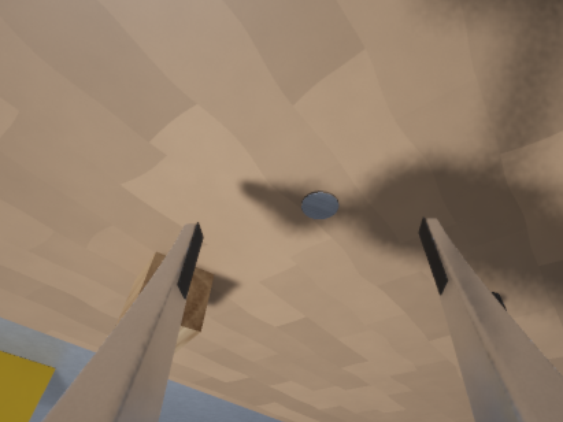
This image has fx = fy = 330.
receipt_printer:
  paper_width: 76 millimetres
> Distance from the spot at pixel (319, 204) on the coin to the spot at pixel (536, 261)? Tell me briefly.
Just about 152 millimetres.
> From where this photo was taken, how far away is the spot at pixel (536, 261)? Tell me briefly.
Depth: 208 millimetres.
